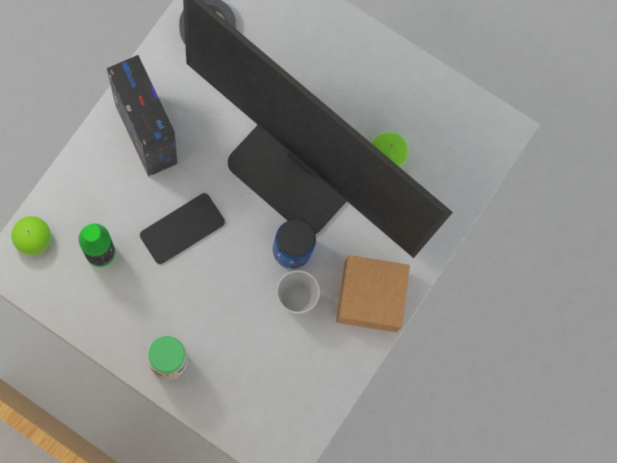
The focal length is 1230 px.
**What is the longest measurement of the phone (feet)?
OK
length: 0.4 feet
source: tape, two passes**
0.4

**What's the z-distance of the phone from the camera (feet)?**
6.1

